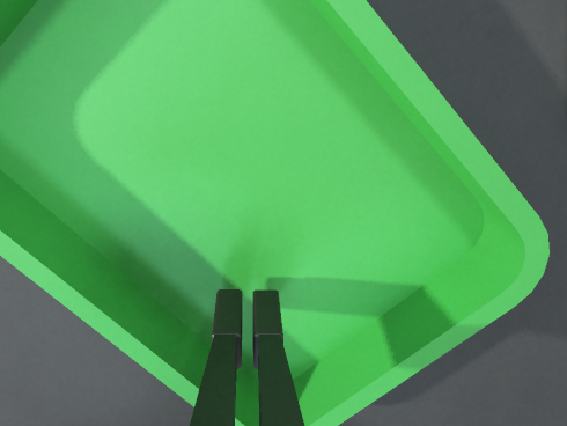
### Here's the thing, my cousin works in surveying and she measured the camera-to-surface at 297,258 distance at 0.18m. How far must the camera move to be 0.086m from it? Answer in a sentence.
It works out to 0.094m.

